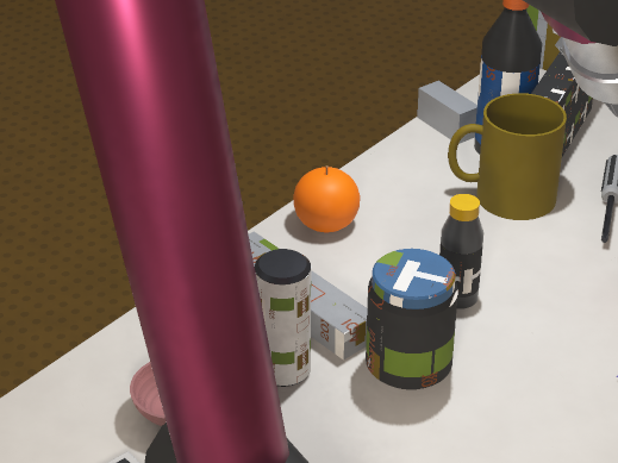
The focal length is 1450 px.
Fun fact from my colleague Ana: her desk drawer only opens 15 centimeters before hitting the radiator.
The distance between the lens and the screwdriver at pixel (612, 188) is 165 centimeters.
